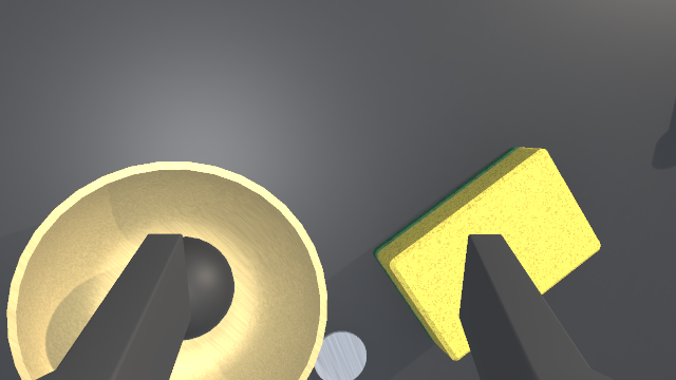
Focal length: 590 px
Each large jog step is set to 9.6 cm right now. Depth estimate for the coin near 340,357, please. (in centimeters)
27 cm
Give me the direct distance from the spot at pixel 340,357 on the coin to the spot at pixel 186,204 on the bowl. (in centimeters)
9.9 cm
